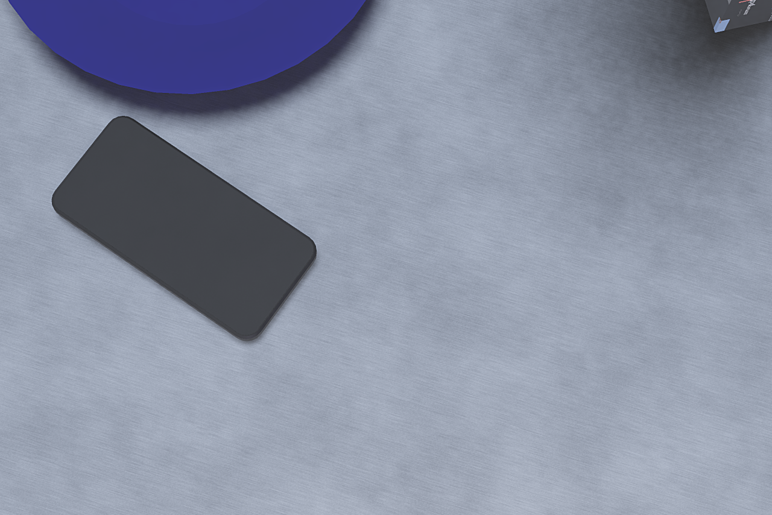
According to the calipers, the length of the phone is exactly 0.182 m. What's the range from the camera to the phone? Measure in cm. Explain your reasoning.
Real span = 18.2 cm (given)
Edge pixels: (83, 156), (287, 297)
Span in pixels = √((287 - 83)² + (297 - 156)²) = 248 px
Focal length ≈ 1580 px
Distance = focal length · real span / span in pixels = 1580 · 18.2 / 248 = 116.0 cm
